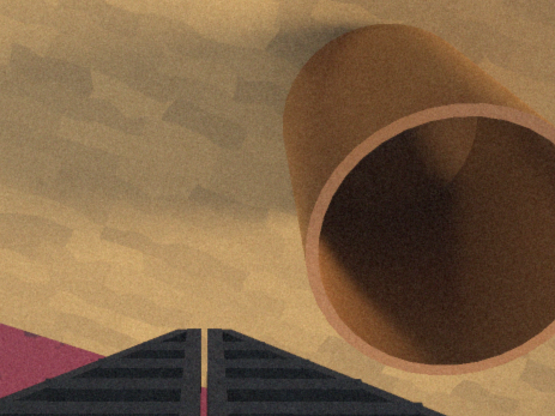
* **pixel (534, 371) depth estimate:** 33.3 cm
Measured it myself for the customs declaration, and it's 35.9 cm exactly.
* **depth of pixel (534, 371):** 35.9 cm
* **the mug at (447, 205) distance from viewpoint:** 30.6 cm
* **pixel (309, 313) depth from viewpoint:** 34.3 cm
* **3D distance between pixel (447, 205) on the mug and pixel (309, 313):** 7.7 cm
